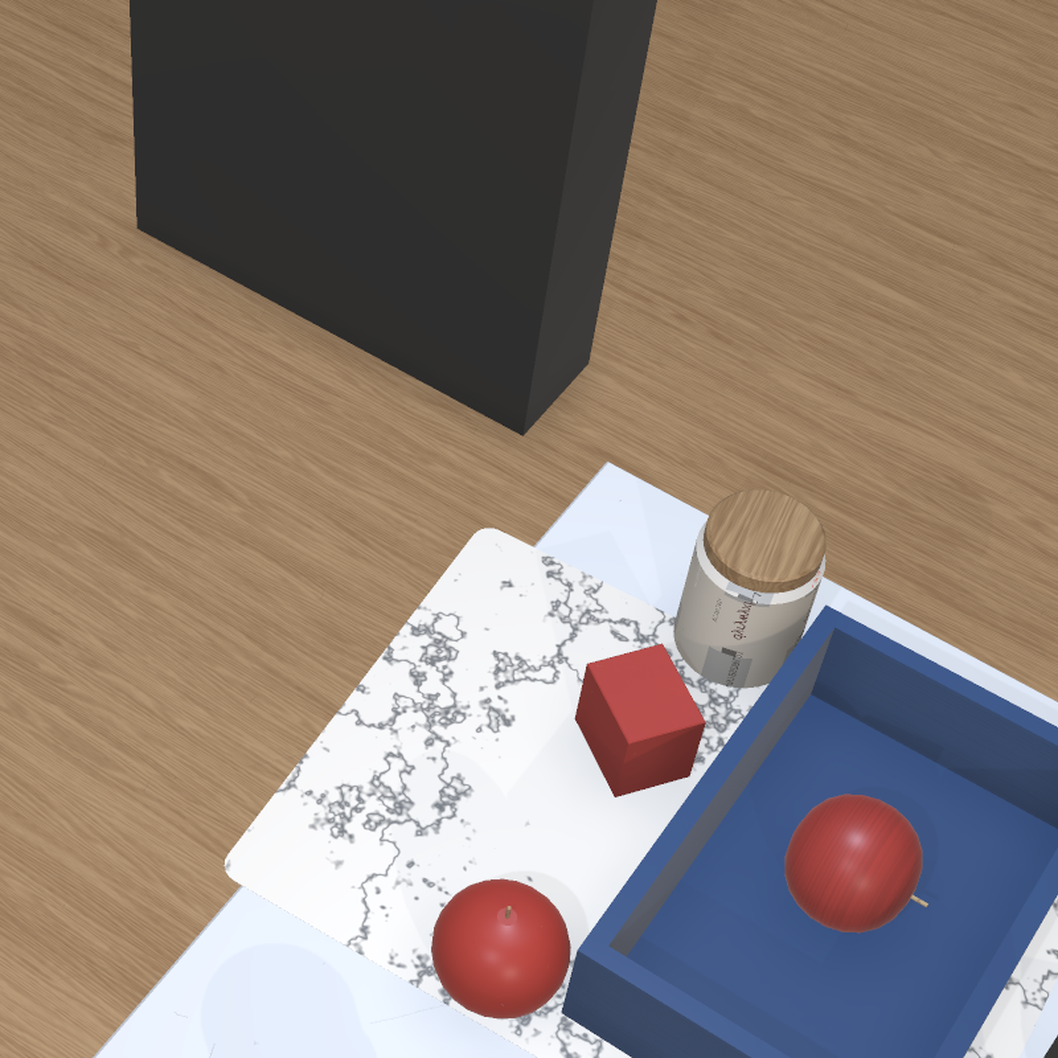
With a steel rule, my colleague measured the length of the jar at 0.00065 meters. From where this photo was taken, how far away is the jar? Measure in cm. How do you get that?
0.00065 meters can't be right, so I'll go by the picture.
Actual span ≈ 13.0 cm
Opposite edges: (717, 683), (781, 493)
Span in pixels = √((781 − 717)² + (683 − 493)²) = 200 px
Focal length ≈ 2270 px
Distance = focal length × actual span ÷ span in pixels = 2270 × 13.0 ÷ 200 = 147.6 cm
